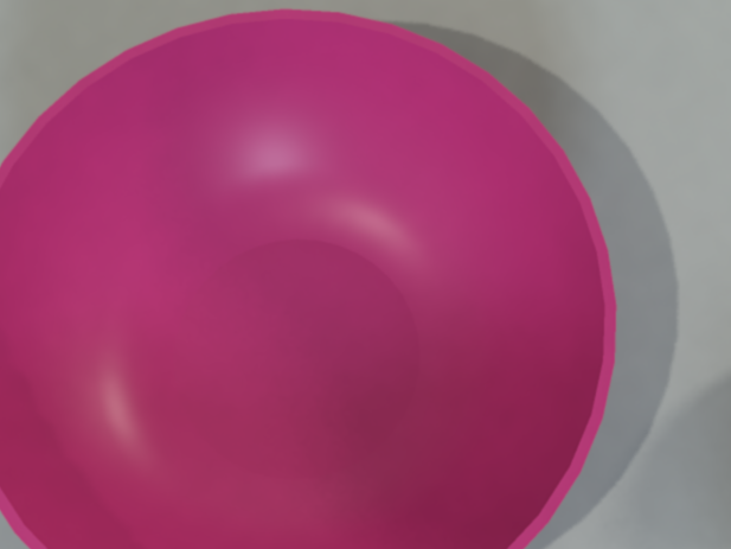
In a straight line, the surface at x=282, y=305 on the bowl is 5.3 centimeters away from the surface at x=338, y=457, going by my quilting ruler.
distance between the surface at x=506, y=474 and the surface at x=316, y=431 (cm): 6.6
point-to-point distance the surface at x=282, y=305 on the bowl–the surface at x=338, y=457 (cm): 5.3
